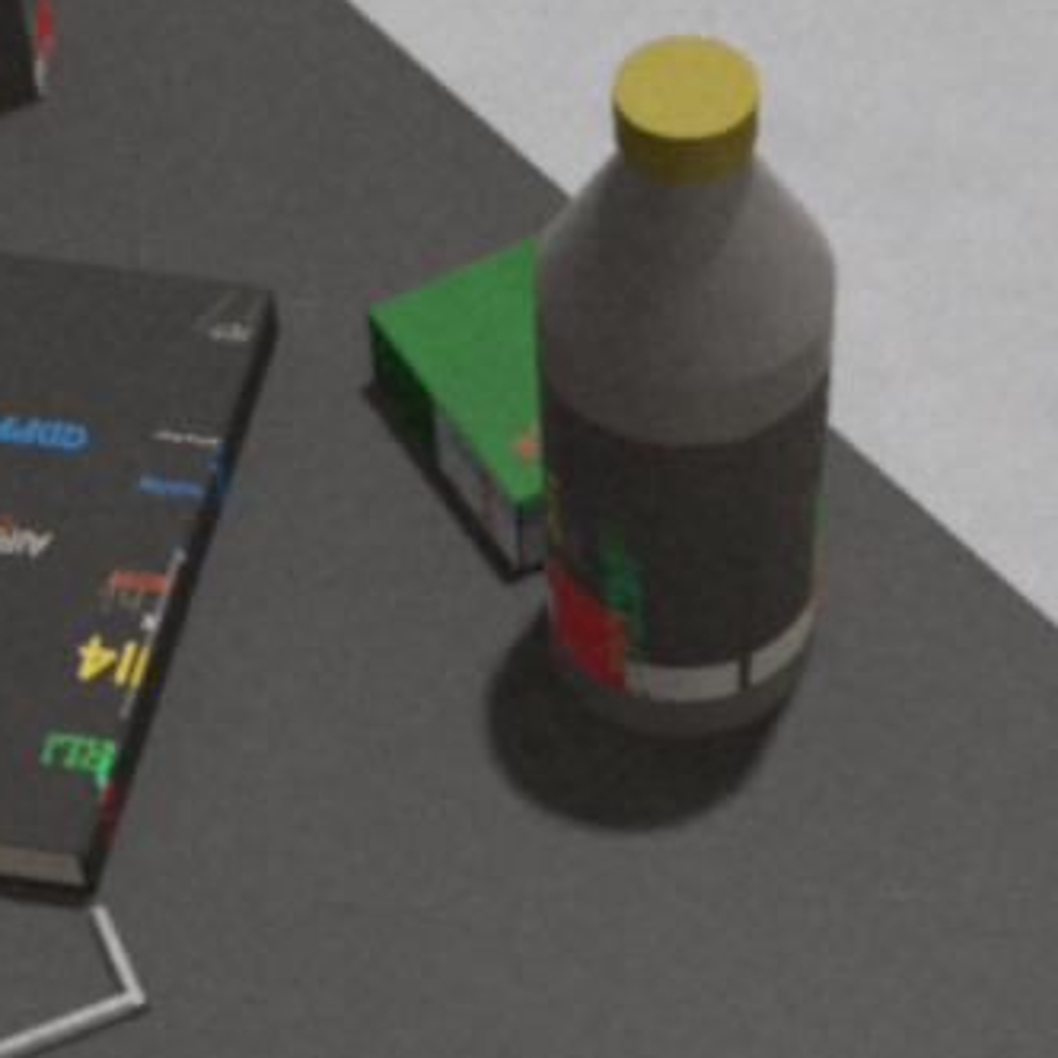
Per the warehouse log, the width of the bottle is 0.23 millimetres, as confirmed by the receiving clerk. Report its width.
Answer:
0.23 millimetres can't be right. It looks like about 64 millimetres.
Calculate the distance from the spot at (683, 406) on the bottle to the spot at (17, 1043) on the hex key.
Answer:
About 210 millimetres.
